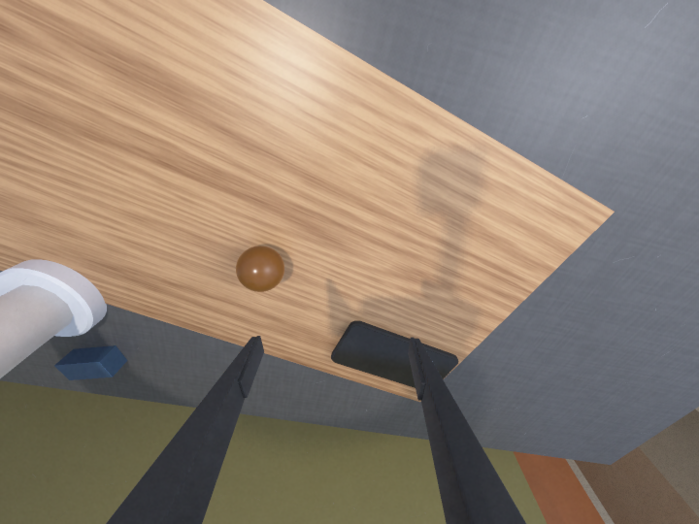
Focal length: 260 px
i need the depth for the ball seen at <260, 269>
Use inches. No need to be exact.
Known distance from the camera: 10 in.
10
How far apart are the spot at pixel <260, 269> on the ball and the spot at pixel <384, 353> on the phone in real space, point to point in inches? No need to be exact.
8
